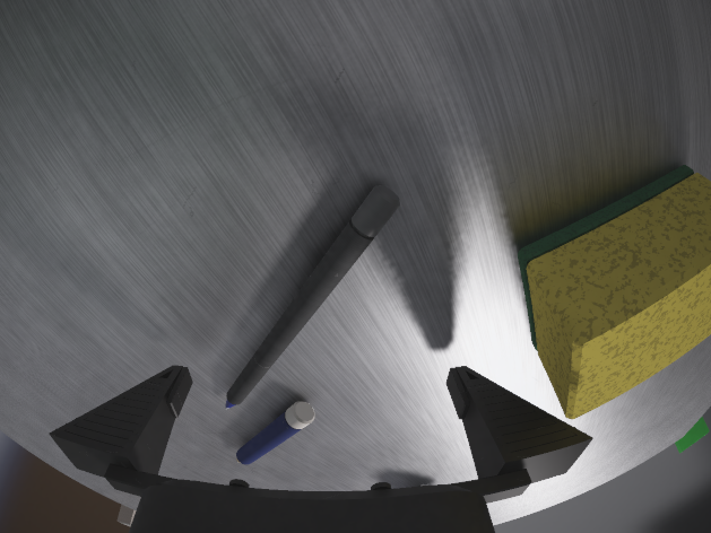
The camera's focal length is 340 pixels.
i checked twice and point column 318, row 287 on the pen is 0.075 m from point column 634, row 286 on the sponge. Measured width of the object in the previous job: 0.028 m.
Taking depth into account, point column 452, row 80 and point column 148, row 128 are 0.066 m apart.
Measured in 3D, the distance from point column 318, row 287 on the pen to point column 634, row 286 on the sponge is 0.075 m.
